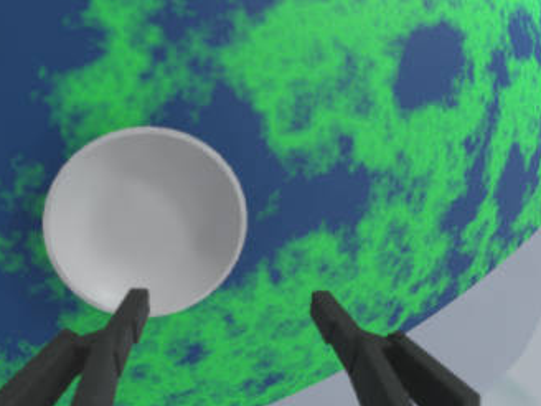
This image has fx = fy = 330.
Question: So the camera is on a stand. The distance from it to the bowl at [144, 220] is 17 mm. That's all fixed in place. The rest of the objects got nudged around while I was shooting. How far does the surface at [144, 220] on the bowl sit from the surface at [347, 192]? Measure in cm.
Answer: The distance is about 13 centimetres.

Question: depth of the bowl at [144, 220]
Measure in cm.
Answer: 17 mm can't be right. It looks like about 17 centimetres.

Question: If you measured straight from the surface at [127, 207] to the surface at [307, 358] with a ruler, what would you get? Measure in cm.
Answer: About 20 centimetres.

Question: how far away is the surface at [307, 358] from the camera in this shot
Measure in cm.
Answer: I'd say 27 centimetres.

